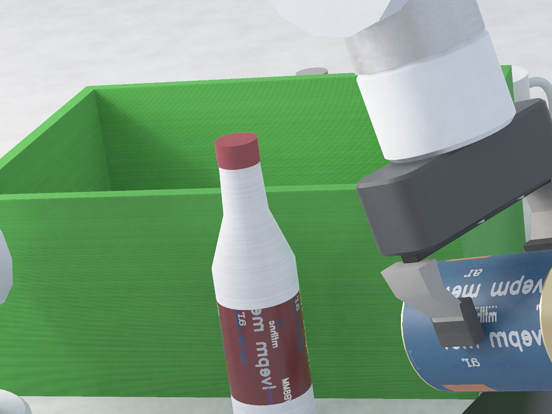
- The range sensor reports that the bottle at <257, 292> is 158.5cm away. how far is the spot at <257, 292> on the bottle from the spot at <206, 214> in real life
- about 14.8cm
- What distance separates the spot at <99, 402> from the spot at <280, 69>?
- about 126.3cm
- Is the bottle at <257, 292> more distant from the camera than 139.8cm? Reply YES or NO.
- YES
